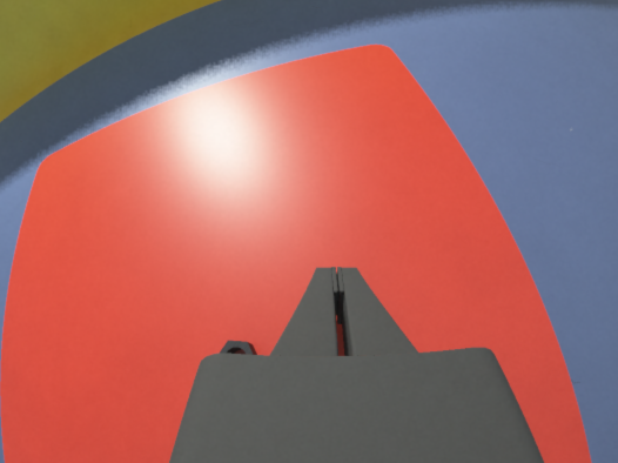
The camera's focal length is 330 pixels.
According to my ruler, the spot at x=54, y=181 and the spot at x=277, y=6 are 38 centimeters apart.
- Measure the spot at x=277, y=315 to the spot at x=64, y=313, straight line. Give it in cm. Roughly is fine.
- Approximately 19 centimeters.
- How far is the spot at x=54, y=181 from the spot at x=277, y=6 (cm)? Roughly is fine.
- 38 centimeters.
